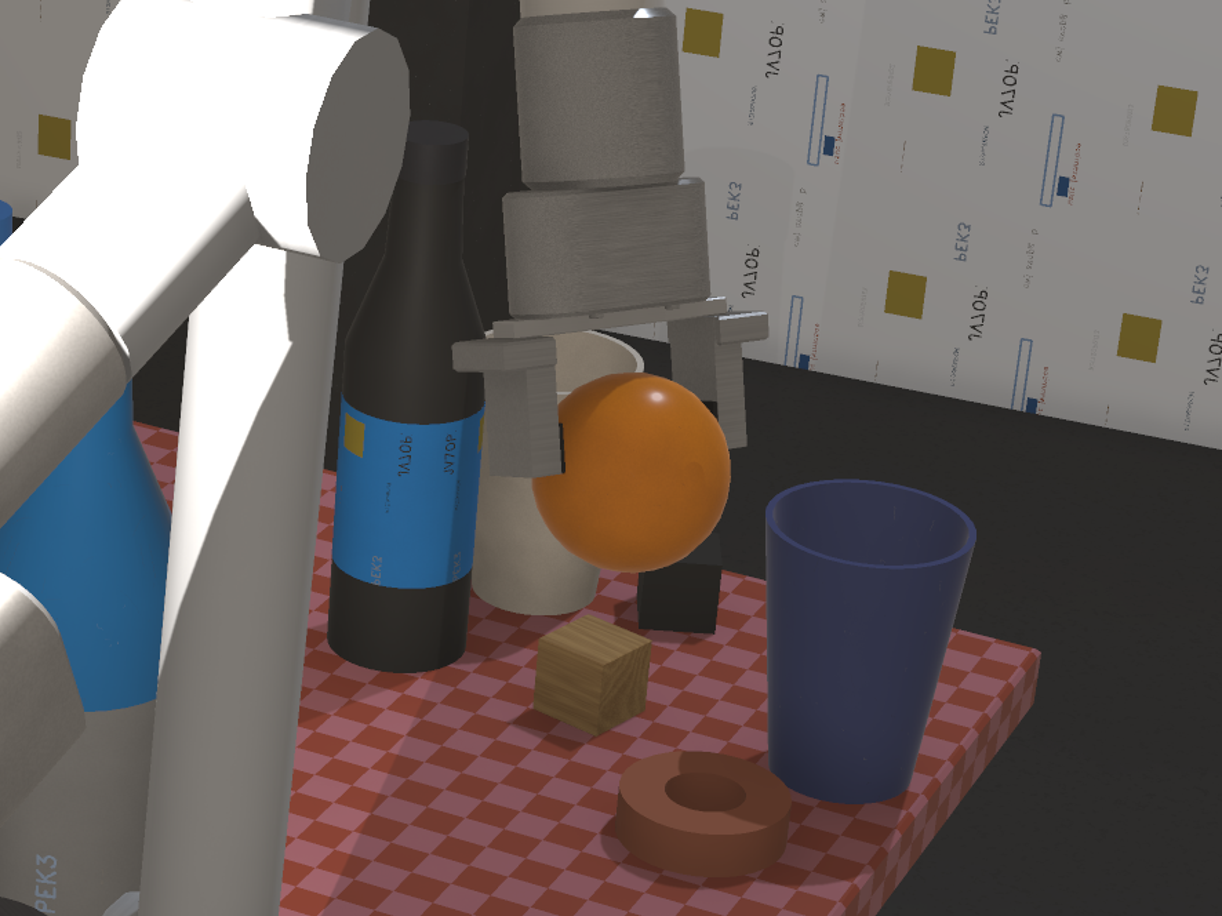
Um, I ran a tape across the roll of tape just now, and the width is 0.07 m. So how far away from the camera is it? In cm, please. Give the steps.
True size ≈ 7.0 cm, as given
Edge pixels: (616, 803), (788, 824)
Size in the image = sqrt((788 - 616)^2 + (824 - 803)^2) = 173 px
Focal length ≈ 3910 px
Distance = focal length * true size / size in the image = 3910 * 7.0 / 173 = 158.2 cm
